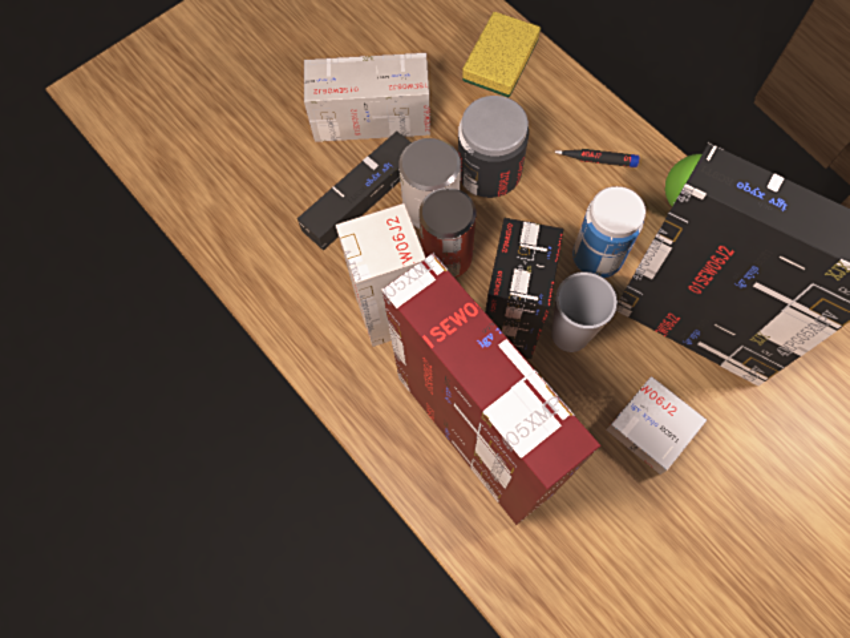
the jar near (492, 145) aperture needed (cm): 8.3
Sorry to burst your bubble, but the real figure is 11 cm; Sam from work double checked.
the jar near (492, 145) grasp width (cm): 11
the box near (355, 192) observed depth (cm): 129.6
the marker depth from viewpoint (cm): 134.4
